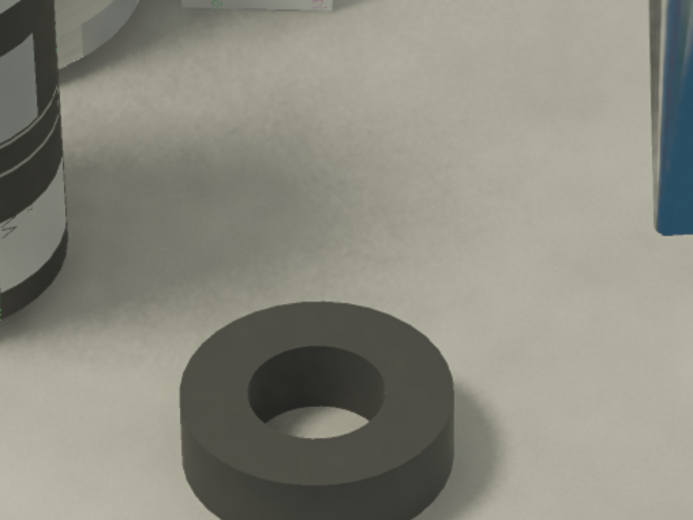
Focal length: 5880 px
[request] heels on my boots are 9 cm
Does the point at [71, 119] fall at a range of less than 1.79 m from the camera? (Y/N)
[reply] Y
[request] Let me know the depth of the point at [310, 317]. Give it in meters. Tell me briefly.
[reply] Roughly 1.38 m from the viewpoint.
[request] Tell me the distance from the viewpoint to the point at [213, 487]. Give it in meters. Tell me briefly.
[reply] Depth: 1.35 m.
